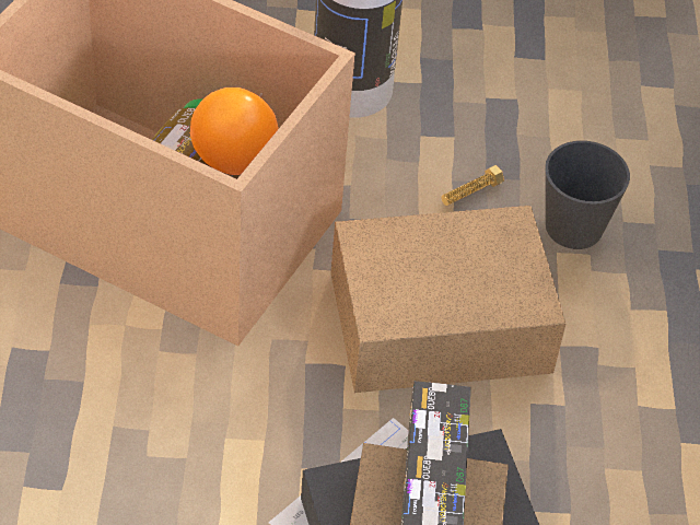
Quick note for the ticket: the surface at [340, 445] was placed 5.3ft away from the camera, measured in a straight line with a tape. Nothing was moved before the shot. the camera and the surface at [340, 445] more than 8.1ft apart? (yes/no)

no

